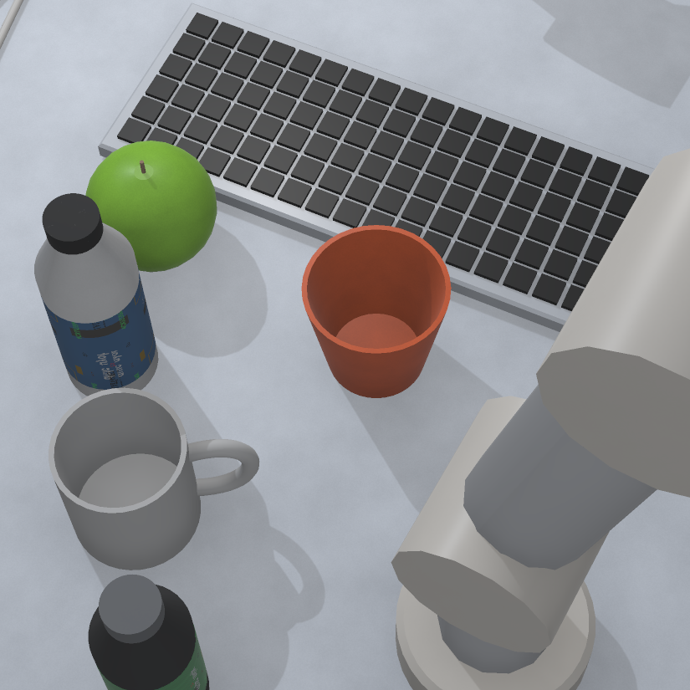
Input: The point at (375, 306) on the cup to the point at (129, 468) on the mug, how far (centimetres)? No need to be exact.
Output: 18 cm
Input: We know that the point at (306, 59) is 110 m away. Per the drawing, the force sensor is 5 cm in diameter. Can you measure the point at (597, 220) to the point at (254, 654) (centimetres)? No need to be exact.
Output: 34 cm
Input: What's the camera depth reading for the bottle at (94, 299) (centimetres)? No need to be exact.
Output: 90 cm
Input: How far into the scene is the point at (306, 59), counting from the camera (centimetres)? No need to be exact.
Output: About 110 cm, going by the photo. Is 110 m a typo?
